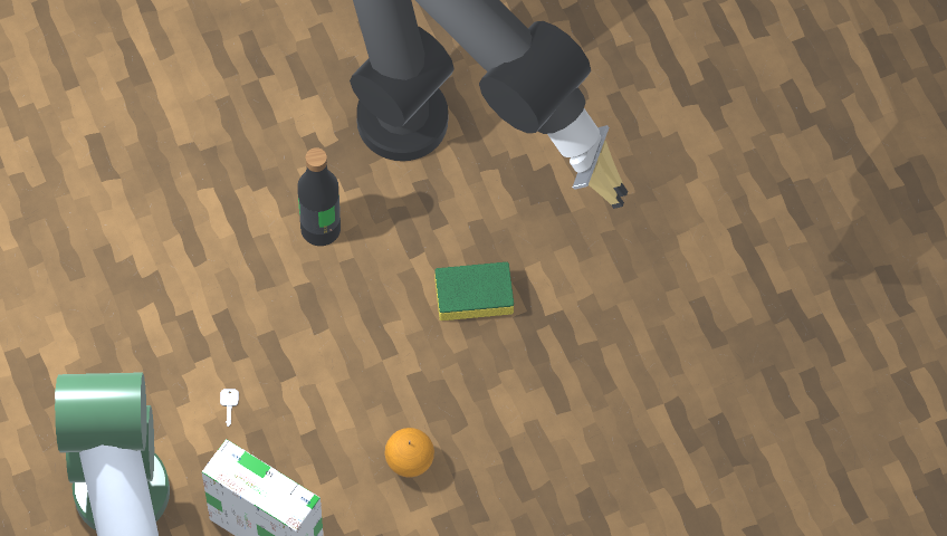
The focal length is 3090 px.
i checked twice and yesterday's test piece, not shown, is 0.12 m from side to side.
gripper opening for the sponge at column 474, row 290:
0.08 m
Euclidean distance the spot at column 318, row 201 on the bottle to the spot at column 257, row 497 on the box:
0.48 m
